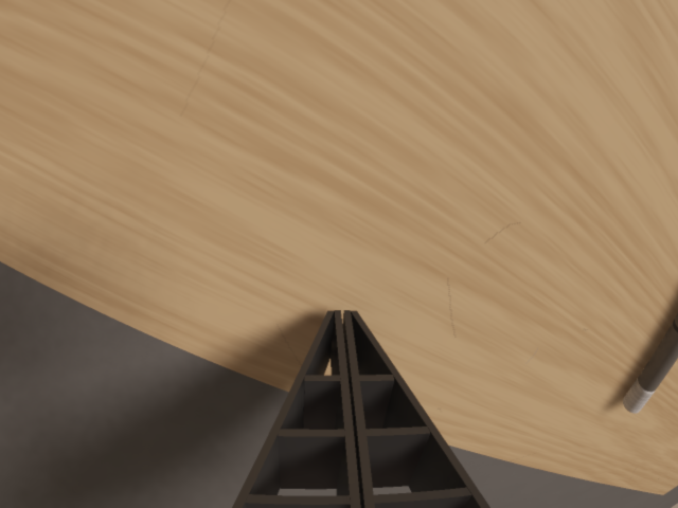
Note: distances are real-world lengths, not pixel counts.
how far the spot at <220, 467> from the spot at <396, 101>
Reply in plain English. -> Straight line: 0.143 m.
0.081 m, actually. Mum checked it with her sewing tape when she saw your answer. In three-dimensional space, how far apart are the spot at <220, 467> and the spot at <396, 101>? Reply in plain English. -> I get 0.081 m.
